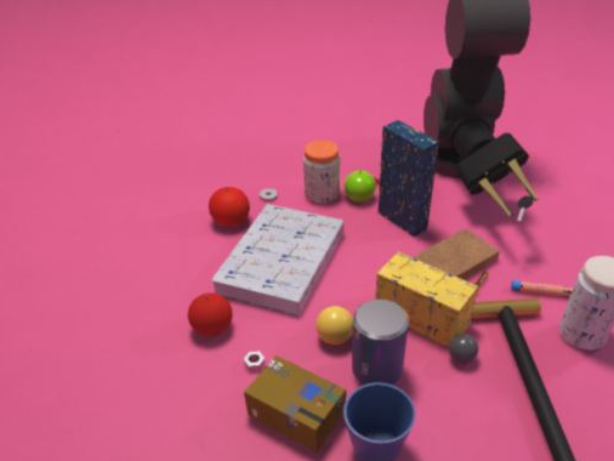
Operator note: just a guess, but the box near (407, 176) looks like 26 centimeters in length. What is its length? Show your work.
Depth ≈ 104.3 cm
Edge pixels: (405, 230), (411, 126)
Span in the image = √((411 − 405)² + (230 − 126)²) = 104 px
Focal length ≈ 600 px
True span = depth × span in the image / focal length = 104.3 × 104 / 600 = 18.1 cm
